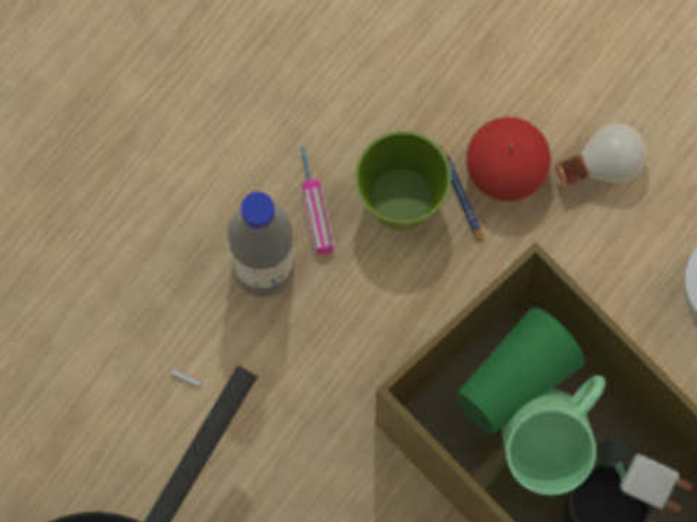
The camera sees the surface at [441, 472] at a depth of 3.05 m.
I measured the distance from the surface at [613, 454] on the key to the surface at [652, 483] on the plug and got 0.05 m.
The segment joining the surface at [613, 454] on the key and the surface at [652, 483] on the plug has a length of 0.05 m.
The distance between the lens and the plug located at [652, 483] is 2.82 m.
